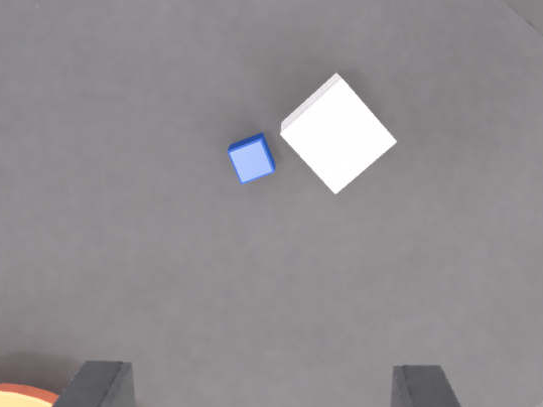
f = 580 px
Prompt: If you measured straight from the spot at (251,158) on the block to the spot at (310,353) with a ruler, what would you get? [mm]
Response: 173

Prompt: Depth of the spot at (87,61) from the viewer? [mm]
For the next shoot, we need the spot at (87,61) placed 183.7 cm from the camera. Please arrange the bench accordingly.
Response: 405

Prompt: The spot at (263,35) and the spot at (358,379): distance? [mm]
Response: 280

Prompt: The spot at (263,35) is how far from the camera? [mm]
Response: 396

